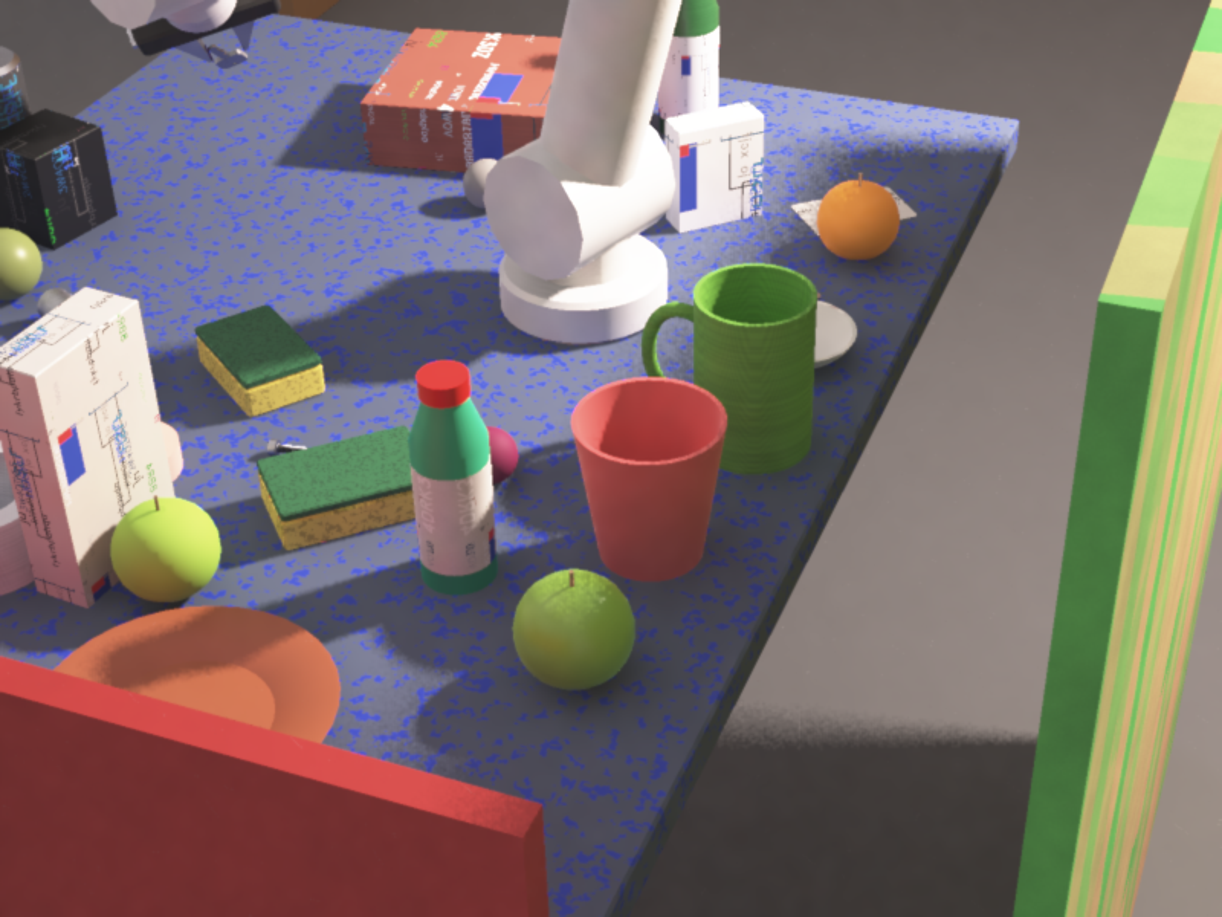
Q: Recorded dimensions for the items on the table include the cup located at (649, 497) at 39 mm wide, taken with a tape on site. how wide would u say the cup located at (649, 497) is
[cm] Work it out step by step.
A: Physical size = 3.9 cm (given)
There's nothing to calculate: the width is 3.9 cm.
